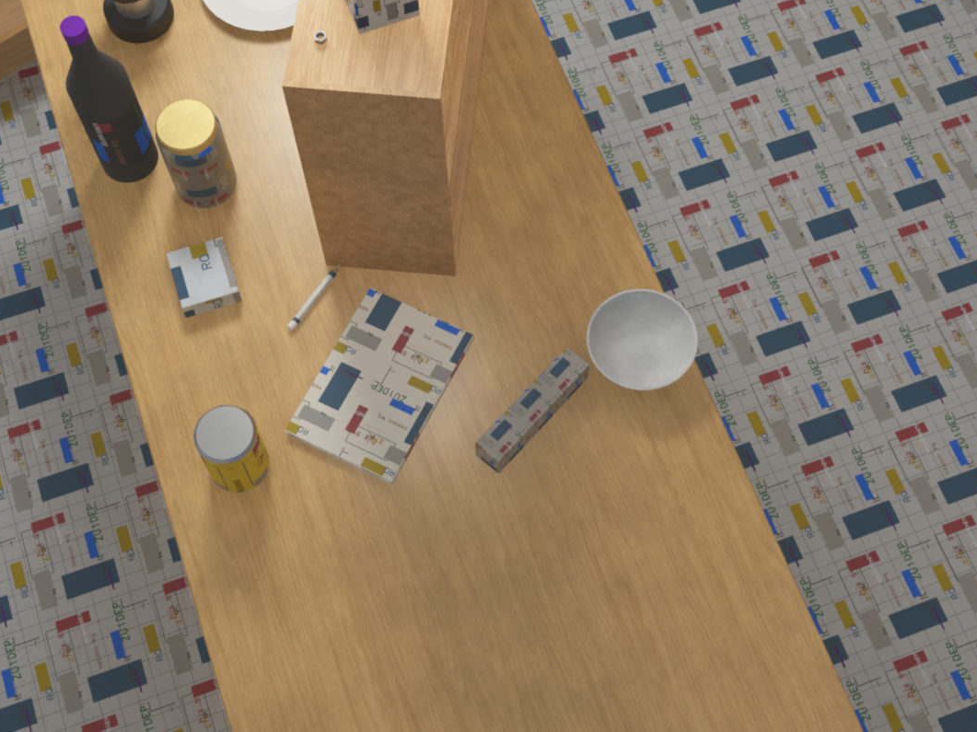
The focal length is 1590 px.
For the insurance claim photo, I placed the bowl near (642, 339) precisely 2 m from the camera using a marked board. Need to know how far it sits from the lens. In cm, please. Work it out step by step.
Distance from the camera = 200.0 cm (given)
No estimate is needed, so the answer is 200.0 cm.
